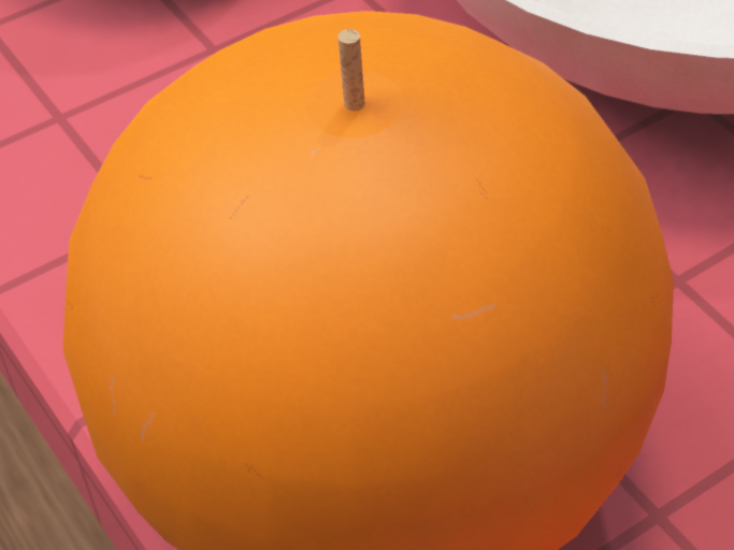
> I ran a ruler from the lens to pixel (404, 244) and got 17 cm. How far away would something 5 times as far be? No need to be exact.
It works out to 85 cm.
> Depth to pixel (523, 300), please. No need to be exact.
It's 17 cm away.
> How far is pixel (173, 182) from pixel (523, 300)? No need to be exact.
Straight line: 4 cm.
